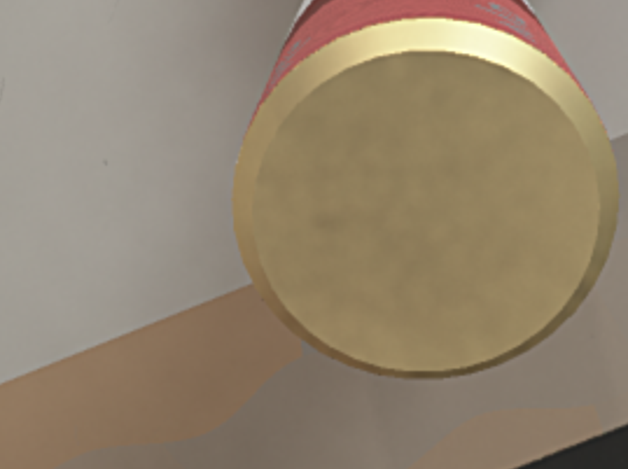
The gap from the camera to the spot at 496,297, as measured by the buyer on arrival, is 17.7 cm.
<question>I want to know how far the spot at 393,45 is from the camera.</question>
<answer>The camera is 16.3 cm from the spot at 393,45.</answer>
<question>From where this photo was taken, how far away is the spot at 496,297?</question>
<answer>It's 17.7 cm away.</answer>
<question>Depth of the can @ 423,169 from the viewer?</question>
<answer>The depth is 16.9 cm.</answer>
